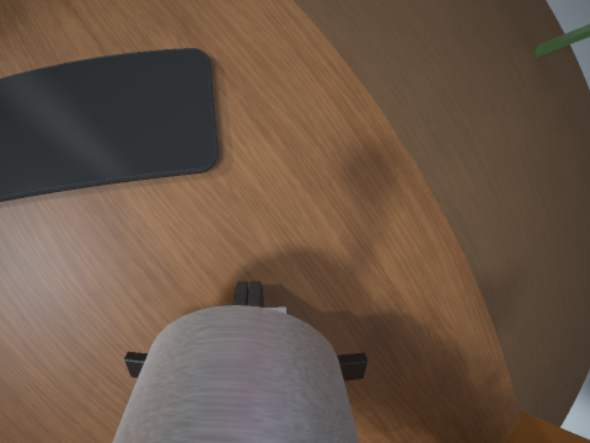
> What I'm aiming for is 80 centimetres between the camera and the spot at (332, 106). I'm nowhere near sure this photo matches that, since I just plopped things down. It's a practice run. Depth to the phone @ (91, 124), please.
13.8 centimetres
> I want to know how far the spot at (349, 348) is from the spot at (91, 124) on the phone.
21.3 centimetres
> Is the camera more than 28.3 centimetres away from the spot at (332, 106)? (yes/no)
no
